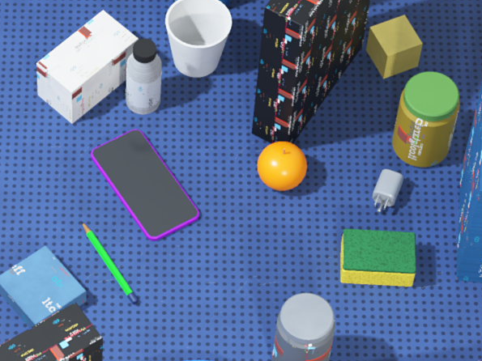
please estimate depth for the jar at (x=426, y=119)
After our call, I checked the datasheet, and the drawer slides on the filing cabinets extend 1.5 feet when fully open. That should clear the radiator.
Approx. 9.4 feet.
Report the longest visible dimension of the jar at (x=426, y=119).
Approx. 0.4 feet.
